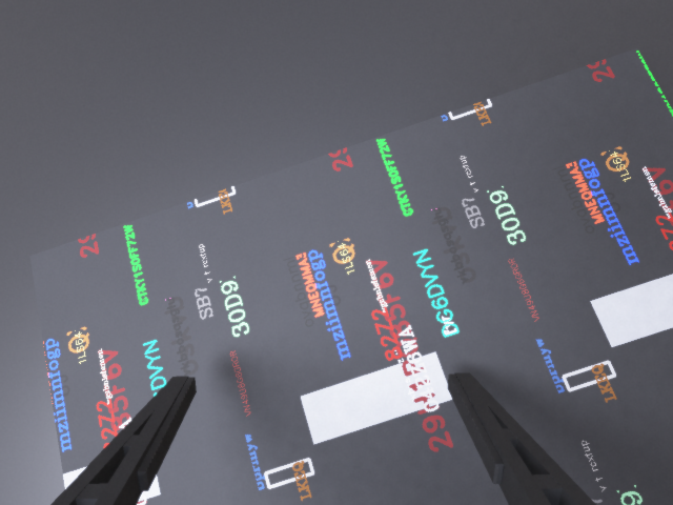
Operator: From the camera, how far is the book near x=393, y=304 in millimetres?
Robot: 125 millimeters
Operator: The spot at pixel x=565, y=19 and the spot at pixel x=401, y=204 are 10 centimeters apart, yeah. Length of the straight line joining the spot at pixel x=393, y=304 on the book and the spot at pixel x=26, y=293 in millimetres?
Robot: 132 millimeters
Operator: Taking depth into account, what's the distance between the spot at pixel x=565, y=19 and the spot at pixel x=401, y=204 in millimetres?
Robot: 100 millimeters
